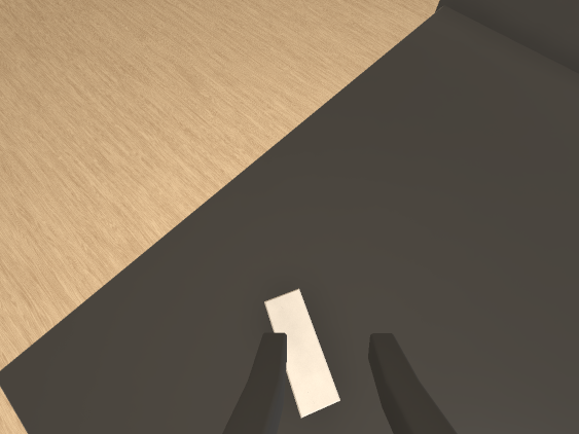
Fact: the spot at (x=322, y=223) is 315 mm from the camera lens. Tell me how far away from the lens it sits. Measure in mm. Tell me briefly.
According to the information above, 315 mm.
